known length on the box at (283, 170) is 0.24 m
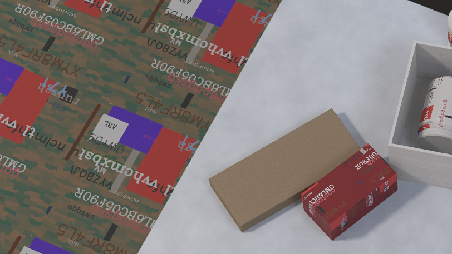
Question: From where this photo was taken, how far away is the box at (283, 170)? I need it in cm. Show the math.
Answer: True span = 24.0 cm (as stated)
Edges: (224, 206), (349, 133)
Span in pixels = √((349 - 224)² + (206 - 133)²) = 145 px
Focal length ≈ 1800 px
Depth = focal length × true span / span in pixels = 1800 × 24.0 / 145 = 297.9 cm
